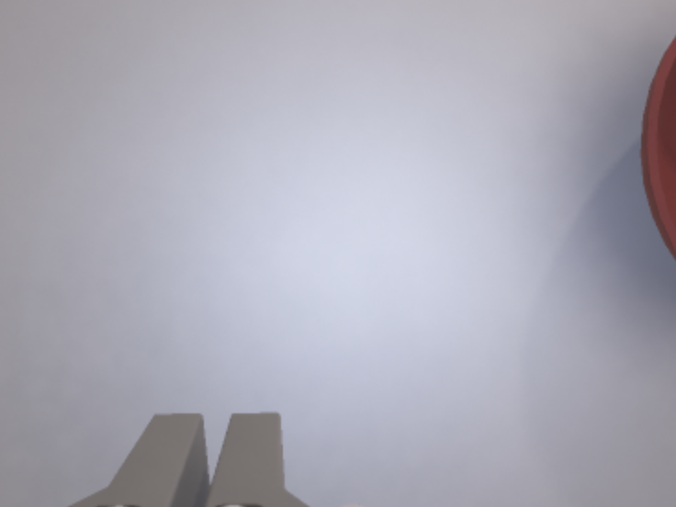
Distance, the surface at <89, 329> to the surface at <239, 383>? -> Estimated: 47mm.
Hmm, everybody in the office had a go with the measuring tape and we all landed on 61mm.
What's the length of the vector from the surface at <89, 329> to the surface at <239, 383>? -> It's 61mm, as stated.
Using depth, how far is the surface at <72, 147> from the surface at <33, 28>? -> Straight line: 48mm.
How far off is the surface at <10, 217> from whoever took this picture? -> That's 319mm.
